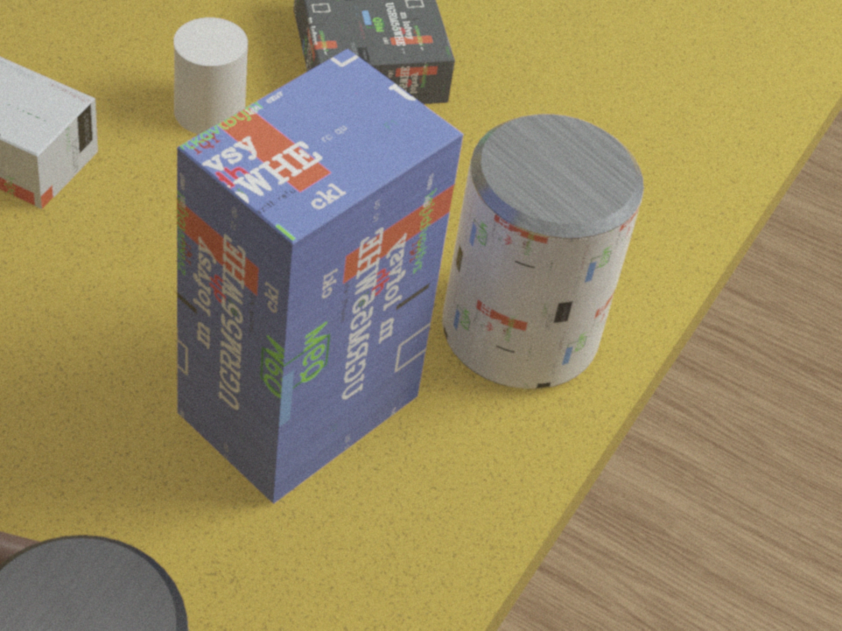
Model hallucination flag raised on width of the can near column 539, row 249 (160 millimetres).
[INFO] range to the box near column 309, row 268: 601 millimetres
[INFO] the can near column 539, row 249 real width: 72 millimetres
